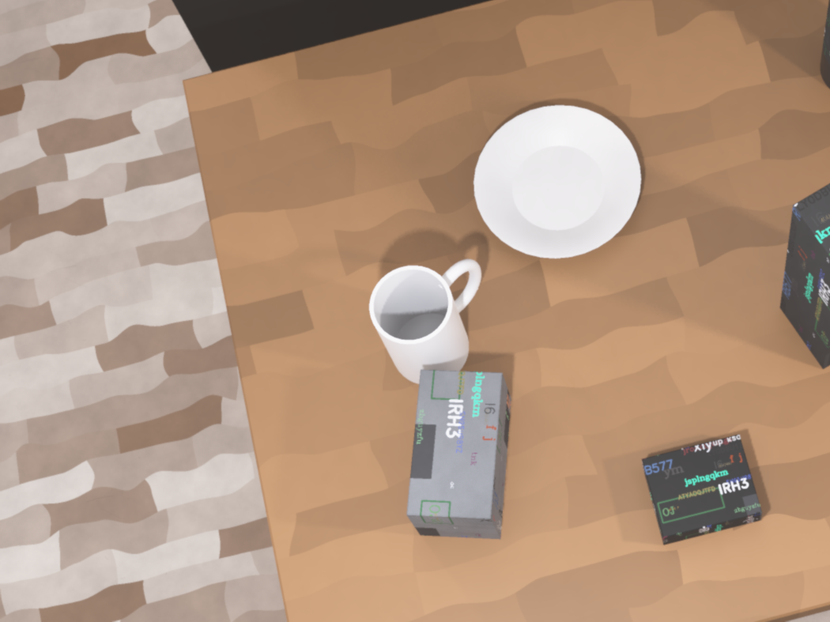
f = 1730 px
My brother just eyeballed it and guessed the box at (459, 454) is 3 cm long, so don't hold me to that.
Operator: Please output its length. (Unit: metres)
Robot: 0.13 m
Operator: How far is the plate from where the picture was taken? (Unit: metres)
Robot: 1.51 m
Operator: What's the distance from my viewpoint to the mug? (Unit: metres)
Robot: 1.47 m
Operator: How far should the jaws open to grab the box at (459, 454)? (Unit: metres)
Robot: 0.08 m
